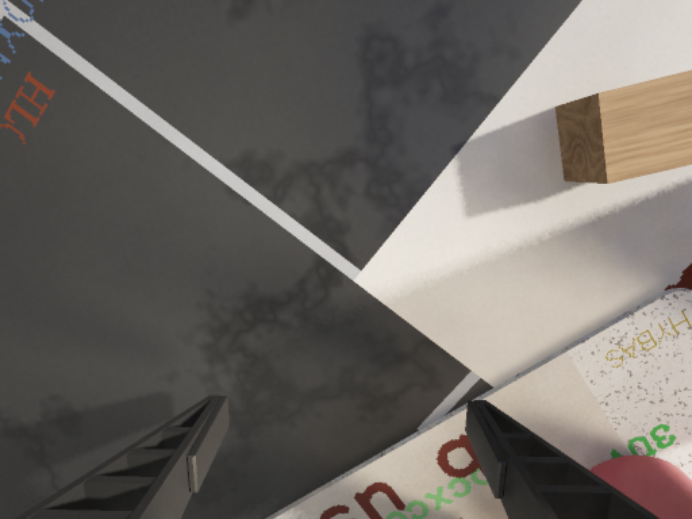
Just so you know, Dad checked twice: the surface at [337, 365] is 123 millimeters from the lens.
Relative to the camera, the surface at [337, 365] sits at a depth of 123 millimeters.
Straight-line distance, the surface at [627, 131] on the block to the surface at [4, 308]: 172 millimeters.
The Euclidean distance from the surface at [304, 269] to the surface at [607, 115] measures 81 millimeters.
